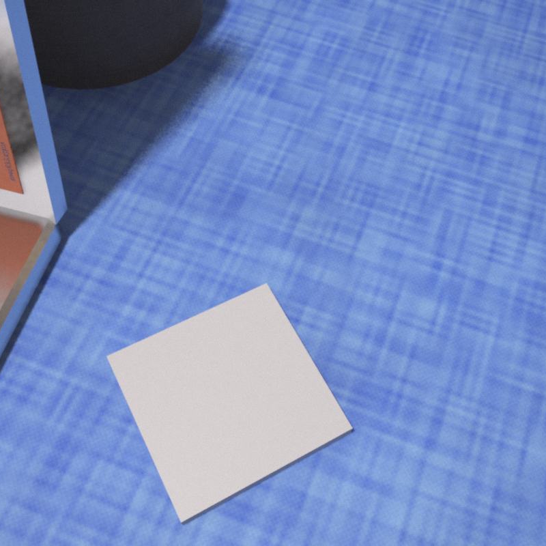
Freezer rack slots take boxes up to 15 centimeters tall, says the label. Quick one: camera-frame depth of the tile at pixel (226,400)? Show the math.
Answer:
Physical span ≈ 5.5 cm
Edges: (144, 440), (313, 363)
Apparent span = √((313 - 144)² + (440 - 363)²) = 186 px
Focal length ≈ 680 px
Depth = focal length · physical span / apparent span = 680 · 5.5 / 186 = 20.1 cm
